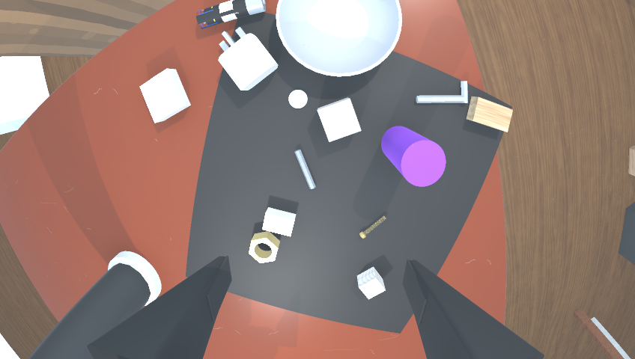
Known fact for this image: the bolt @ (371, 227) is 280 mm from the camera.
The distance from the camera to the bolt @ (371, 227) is 280 mm.
